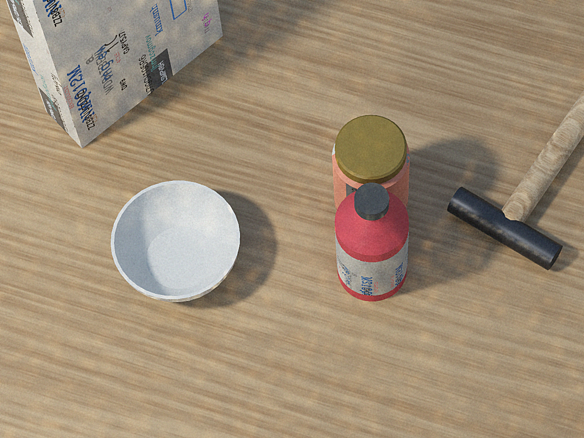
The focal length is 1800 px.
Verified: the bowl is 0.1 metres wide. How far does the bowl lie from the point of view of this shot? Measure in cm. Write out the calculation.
Actual size ≈ 10.0 cm (given)
Endpoints: (110, 241), (239, 241)
Size in pixels = 239 − 110 = 129 px
Distance from the camera = focal length × actual size / size in pixels = 1800 × 10.0 / 129 = 139.5 cm
